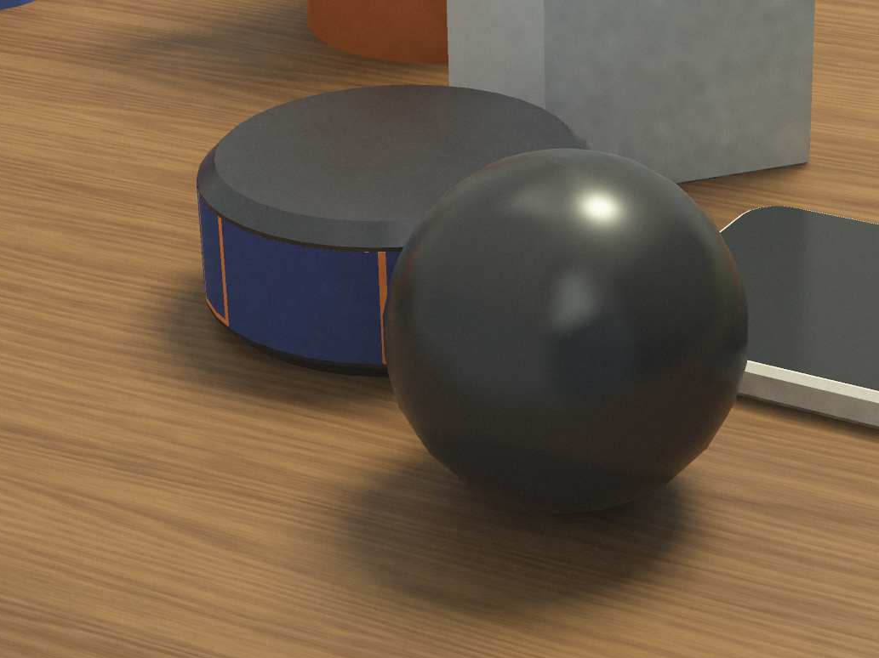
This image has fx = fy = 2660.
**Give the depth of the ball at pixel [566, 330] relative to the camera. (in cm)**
That's 45.5 centimeters.

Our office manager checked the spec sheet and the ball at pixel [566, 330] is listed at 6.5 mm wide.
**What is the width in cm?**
It looks closer to 6.5 centimeters, so I'd double-check that 6.5 mm.

